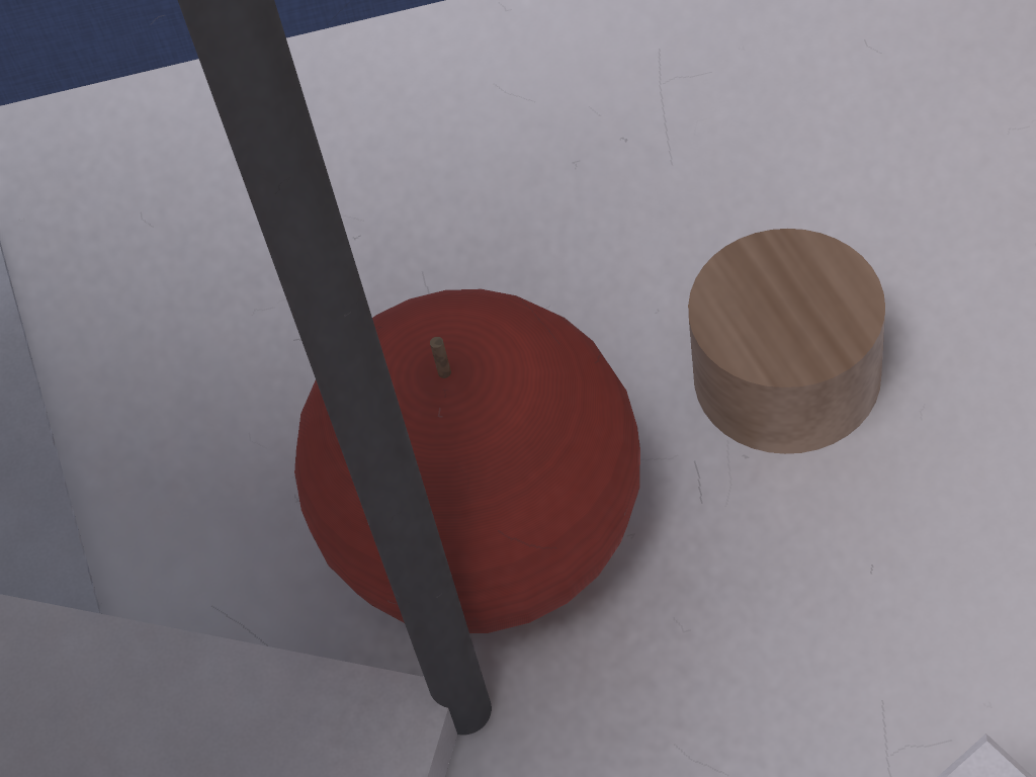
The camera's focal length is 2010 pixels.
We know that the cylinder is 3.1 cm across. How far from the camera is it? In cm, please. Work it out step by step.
Real span = 3.1 cm, as given
Endpoints: (691, 341), (882, 341)
Span in the image = 882 - 691 = 191 px
Depth = focal length × real span / span in the image = 2010 × 3.1 / 191 = 32.6 cm
